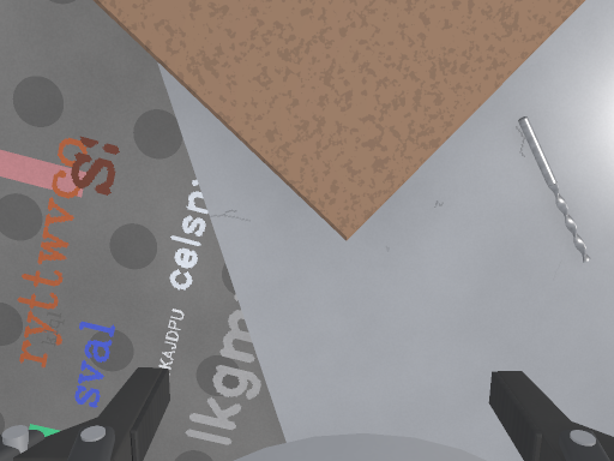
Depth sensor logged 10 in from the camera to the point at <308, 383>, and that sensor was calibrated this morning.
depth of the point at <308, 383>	10 in
